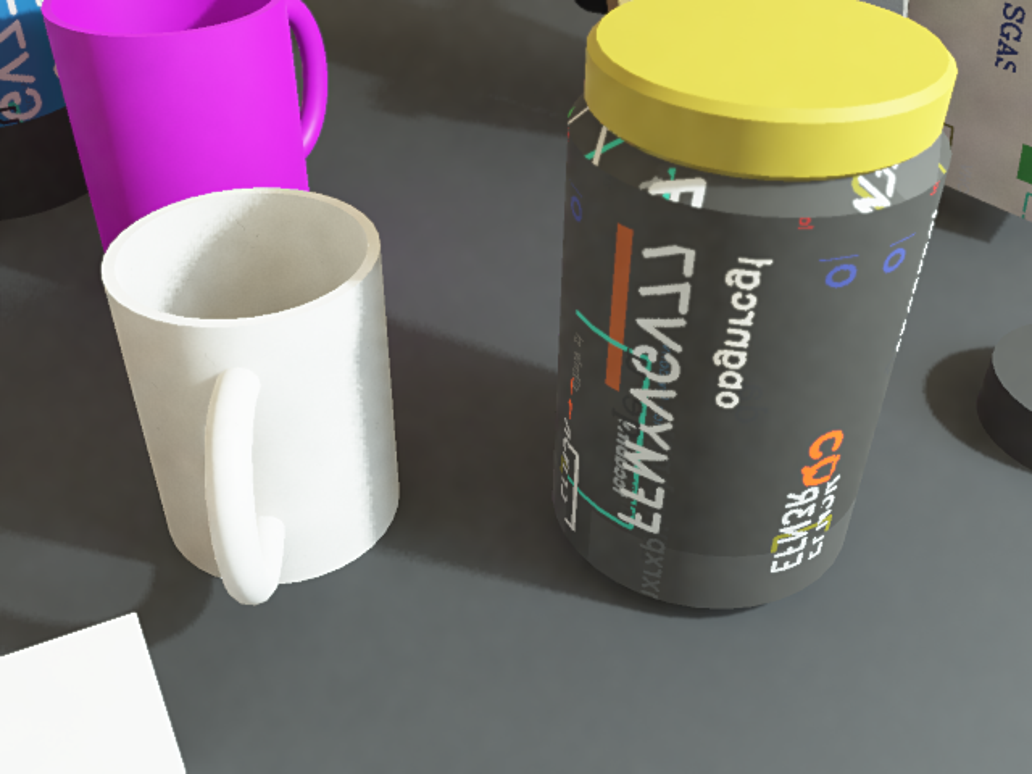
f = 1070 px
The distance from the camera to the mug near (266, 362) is 10 in.
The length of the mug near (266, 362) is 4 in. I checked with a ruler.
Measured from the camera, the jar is 8 in away.
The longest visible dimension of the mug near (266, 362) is 4 in.
